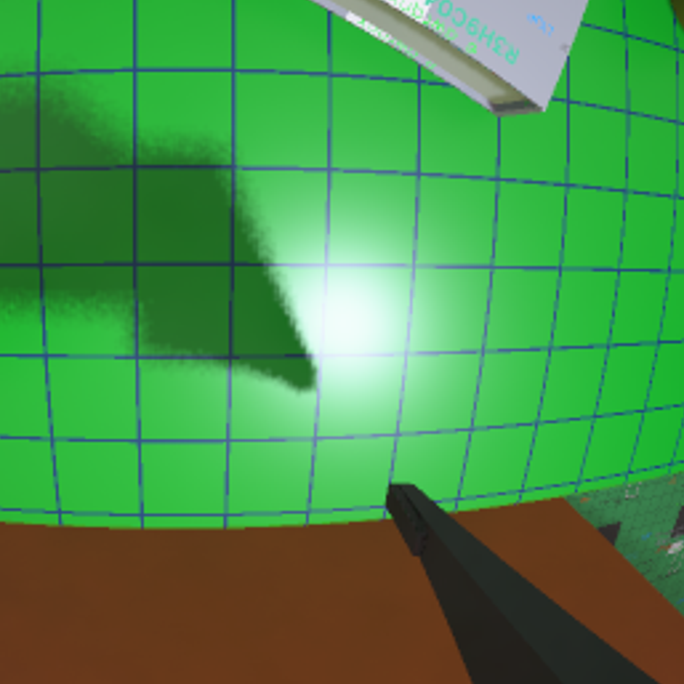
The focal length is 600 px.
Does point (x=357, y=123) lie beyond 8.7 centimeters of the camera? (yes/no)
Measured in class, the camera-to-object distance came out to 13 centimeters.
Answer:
Yes.
